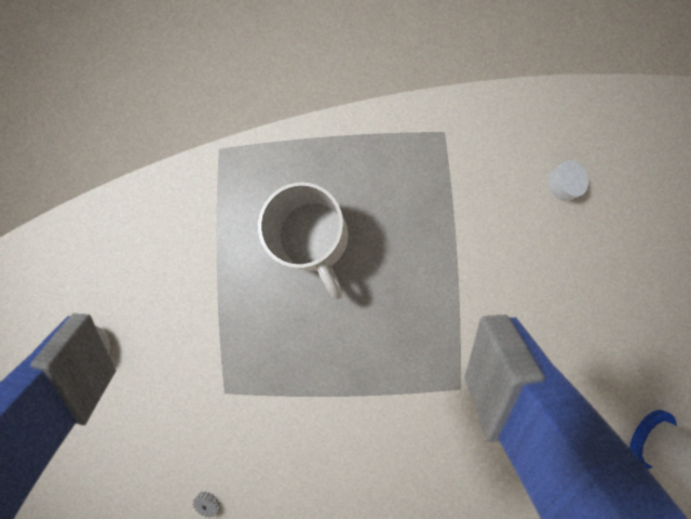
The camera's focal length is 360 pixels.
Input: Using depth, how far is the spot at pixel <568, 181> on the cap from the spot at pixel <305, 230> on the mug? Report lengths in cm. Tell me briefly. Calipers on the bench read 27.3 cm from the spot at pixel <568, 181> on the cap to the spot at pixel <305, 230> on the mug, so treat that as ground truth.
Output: Straight line: 27.3 cm.
